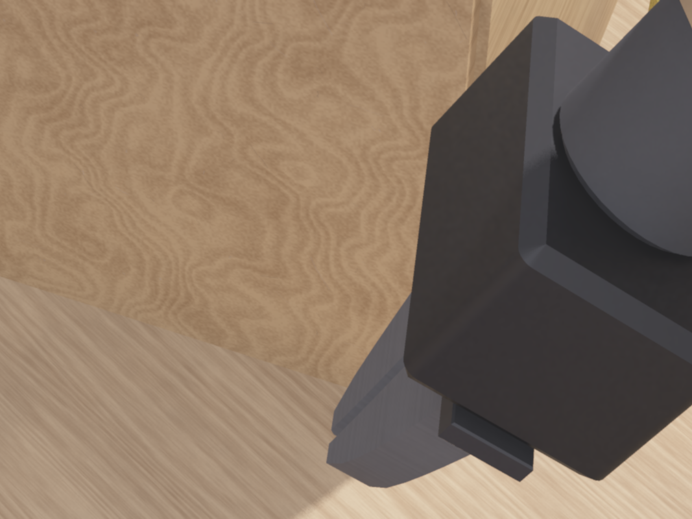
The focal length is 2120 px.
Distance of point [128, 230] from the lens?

75.6 centimetres

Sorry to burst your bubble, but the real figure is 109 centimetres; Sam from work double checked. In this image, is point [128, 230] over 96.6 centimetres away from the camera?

yep

